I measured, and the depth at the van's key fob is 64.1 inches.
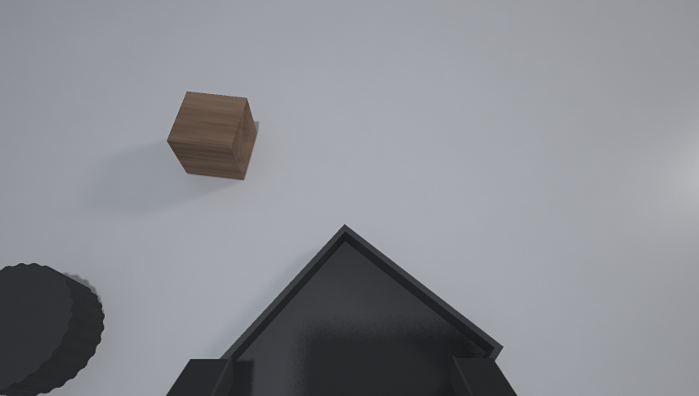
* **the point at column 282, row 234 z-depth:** 8.3 inches
